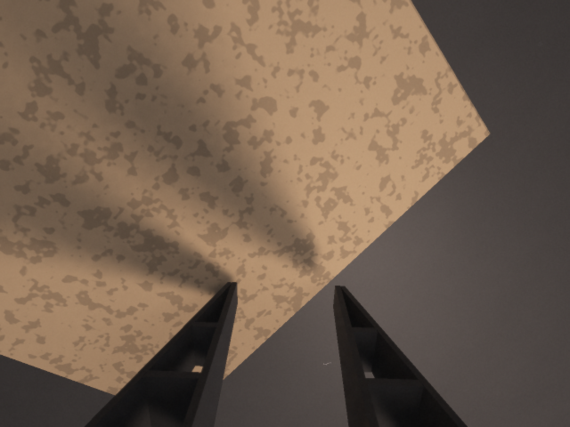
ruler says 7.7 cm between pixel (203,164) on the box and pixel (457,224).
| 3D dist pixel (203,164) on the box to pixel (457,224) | 7.7 cm |
